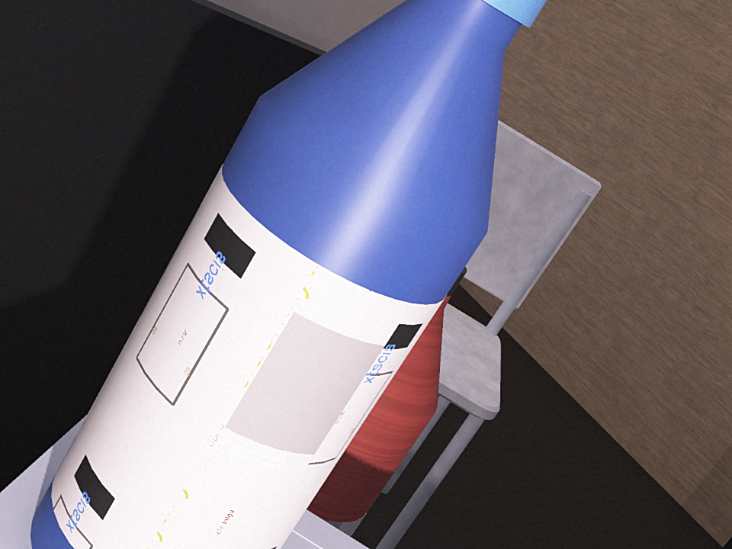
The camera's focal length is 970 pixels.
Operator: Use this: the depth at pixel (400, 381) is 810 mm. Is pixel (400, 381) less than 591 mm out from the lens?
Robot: Nope.
